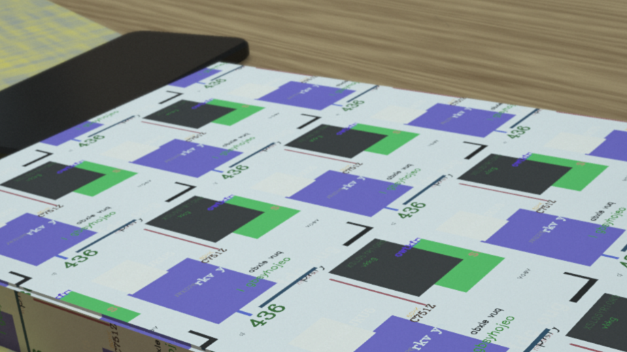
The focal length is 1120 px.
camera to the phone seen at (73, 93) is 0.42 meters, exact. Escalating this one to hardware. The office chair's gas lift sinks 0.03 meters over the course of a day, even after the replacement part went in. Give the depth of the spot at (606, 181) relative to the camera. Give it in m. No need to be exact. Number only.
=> 0.28
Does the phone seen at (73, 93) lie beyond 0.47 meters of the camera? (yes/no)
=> No.
